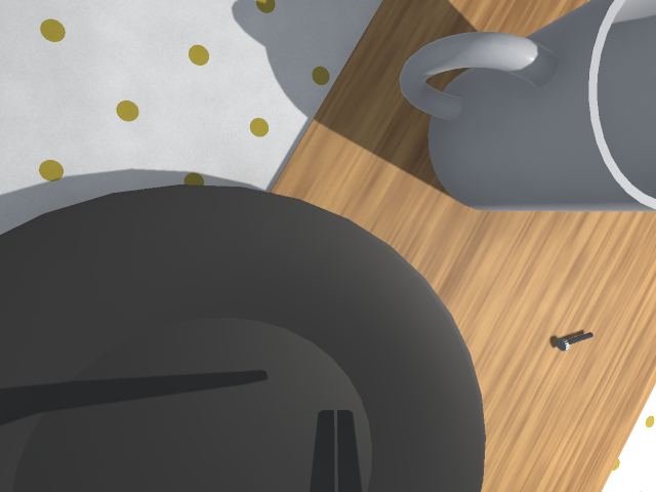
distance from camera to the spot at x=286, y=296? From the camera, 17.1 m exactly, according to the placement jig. It looks closer to 17.1 cm, so I'd double-check that 17.1 m.
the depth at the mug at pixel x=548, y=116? approximately 12.3 cm
